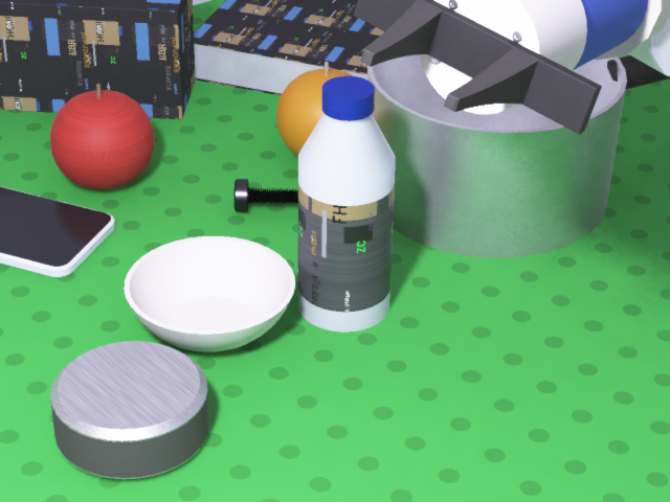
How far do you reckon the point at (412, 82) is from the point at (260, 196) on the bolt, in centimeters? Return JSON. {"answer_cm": 14.5}
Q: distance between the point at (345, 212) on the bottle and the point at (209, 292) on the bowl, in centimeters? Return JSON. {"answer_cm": 12}
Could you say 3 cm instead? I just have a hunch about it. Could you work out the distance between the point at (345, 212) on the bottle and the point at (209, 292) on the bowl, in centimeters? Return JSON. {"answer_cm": 12}
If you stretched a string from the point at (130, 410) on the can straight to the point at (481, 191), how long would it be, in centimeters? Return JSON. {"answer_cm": 28.4}
